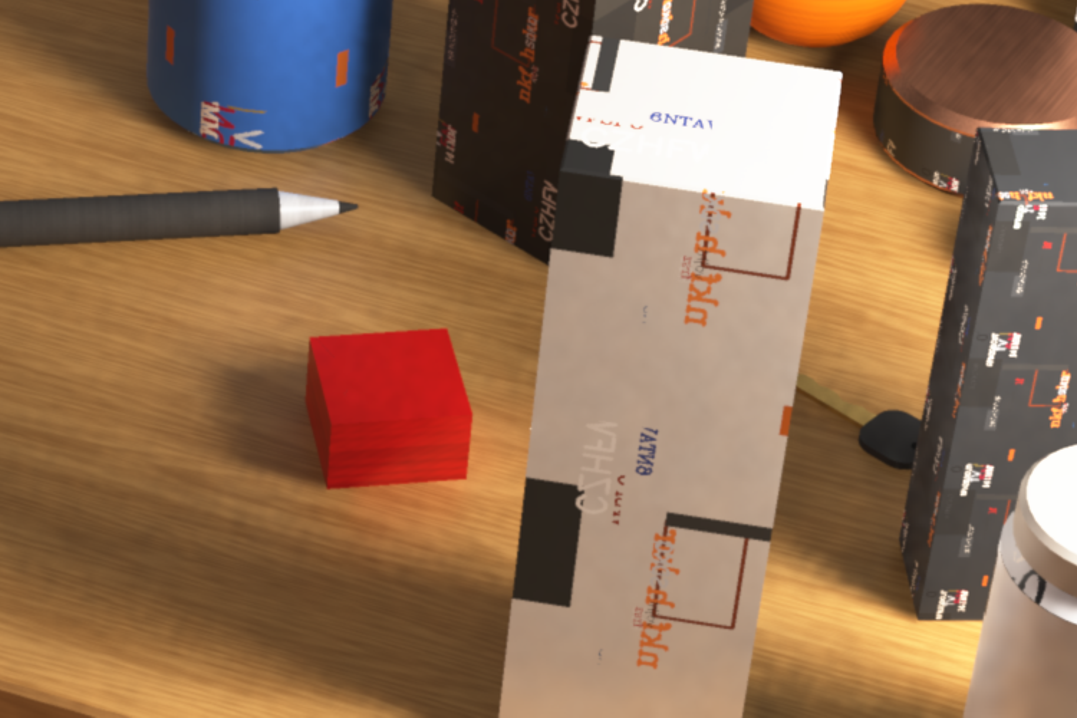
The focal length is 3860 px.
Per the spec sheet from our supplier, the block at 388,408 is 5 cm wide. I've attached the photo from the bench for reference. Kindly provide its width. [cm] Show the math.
Real size ~ 5.0 cm, as given
There's nothing to calculate: the width is 5.0 cm.
